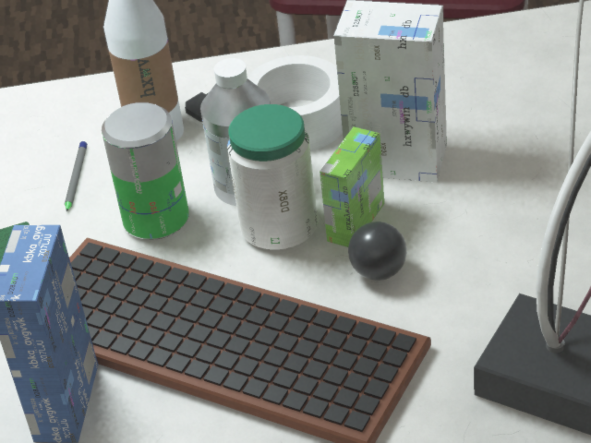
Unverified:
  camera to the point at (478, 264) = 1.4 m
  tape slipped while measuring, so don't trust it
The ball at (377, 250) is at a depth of 1.28 m.
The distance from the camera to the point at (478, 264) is 1.32 m.
